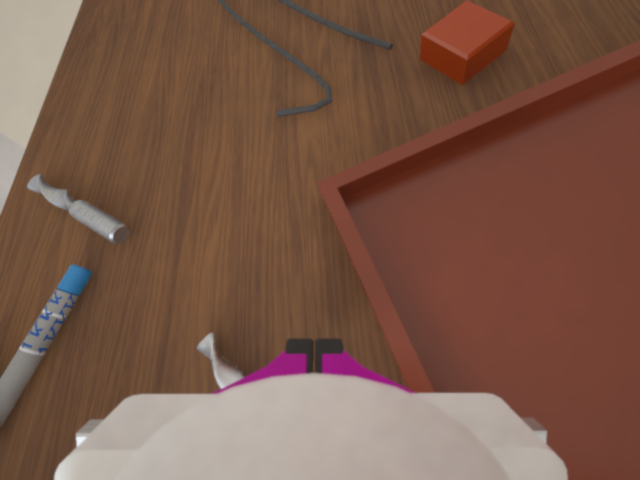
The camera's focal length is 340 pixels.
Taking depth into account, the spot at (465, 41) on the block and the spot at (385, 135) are 0.06 metres apart.
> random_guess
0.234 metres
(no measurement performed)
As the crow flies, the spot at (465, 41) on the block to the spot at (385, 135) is 0.06 metres.
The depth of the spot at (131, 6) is 0.296 metres.
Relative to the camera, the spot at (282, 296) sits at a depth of 0.158 metres.
